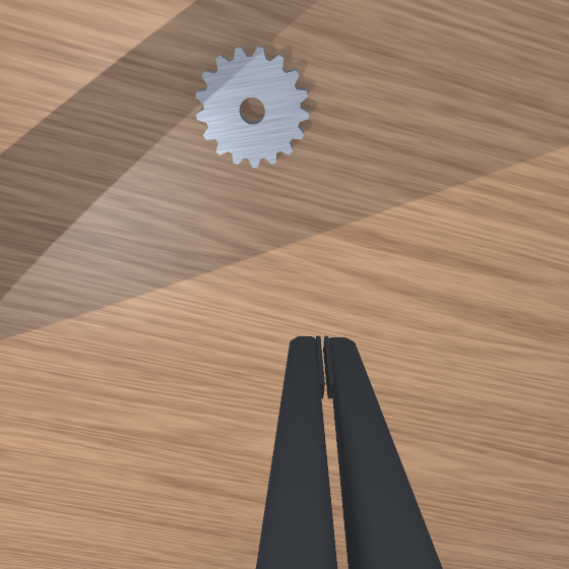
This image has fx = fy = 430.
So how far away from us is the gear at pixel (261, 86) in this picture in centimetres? approx. 21.9 cm
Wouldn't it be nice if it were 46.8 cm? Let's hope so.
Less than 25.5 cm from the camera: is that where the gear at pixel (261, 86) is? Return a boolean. true
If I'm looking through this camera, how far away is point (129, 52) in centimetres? approx. 21.9 cm
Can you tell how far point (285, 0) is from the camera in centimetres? approx. 20.6 cm
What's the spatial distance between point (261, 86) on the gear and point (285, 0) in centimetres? approx. 3.9 cm
